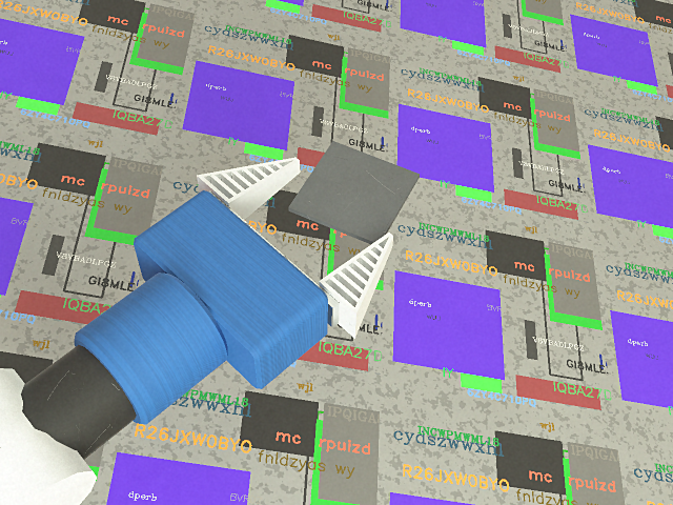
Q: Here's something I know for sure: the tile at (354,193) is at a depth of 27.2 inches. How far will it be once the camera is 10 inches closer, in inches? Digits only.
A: 17.2
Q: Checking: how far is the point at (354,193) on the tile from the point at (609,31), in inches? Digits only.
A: 24.5
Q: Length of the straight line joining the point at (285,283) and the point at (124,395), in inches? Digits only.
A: 4.8
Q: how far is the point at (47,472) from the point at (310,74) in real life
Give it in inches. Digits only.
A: 22.8
